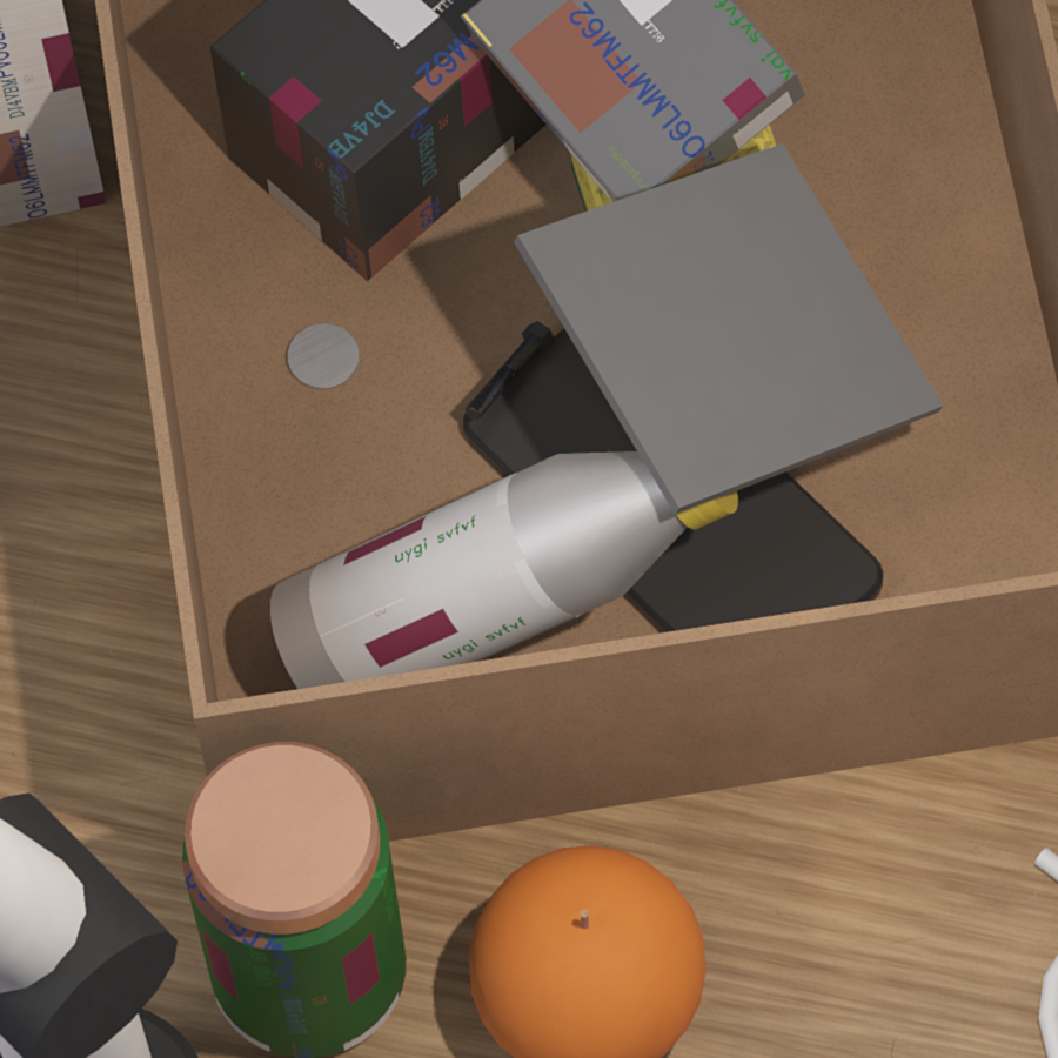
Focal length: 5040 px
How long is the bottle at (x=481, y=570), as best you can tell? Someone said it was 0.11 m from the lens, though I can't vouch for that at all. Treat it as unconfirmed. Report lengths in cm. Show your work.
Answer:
Distance: about 158.0 cm
Edge pixels: (284, 664), (661, 492)
Apparent size = sqrt((661 - 284)^2 + (664 - 492)^2) = 414 px
Physical size = distance * apparent size / focal length = 158.0 * 414 / 5040 = 13.0 cm
